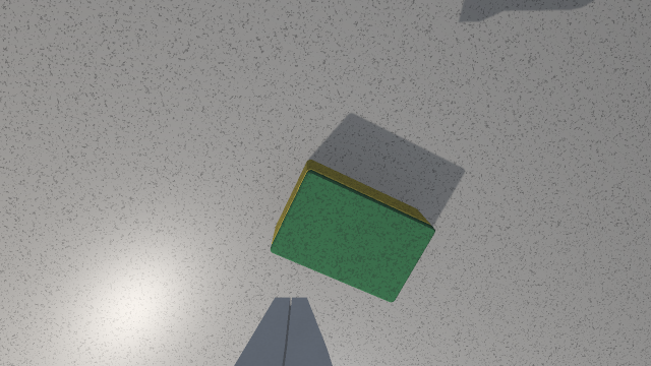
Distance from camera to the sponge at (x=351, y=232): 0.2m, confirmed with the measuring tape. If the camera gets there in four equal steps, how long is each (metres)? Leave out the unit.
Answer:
0.05
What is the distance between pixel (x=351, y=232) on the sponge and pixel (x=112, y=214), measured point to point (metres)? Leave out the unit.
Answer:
0.147
